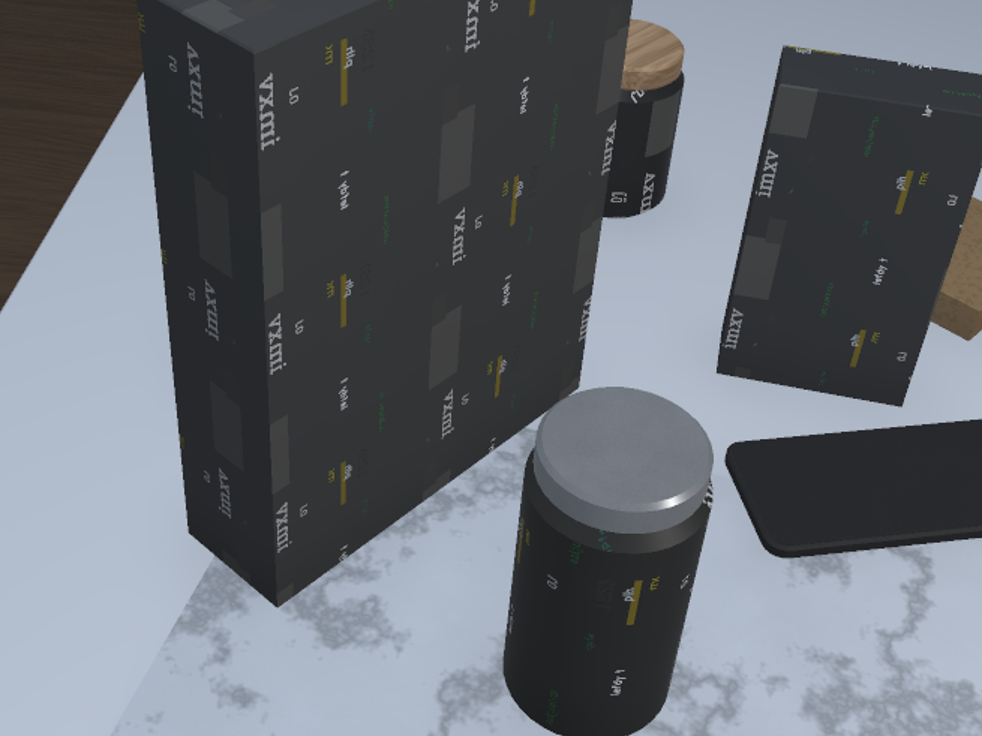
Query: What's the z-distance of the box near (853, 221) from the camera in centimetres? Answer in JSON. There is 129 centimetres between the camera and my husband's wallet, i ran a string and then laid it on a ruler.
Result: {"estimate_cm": 68.1}
